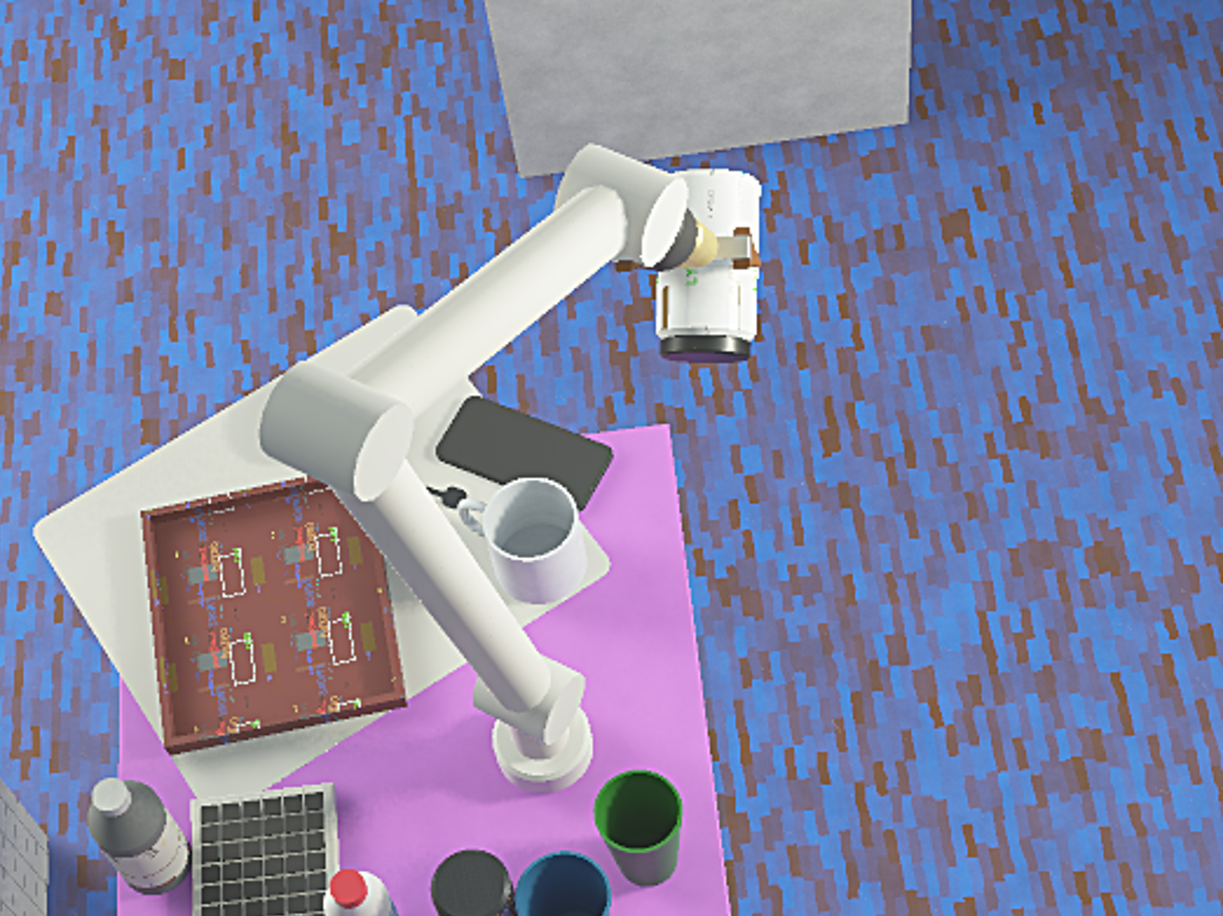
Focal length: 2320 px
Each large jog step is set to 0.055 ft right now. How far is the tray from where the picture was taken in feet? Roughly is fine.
7 ft from the camera.
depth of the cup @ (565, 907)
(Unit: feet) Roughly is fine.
About 7 ft from the camera.
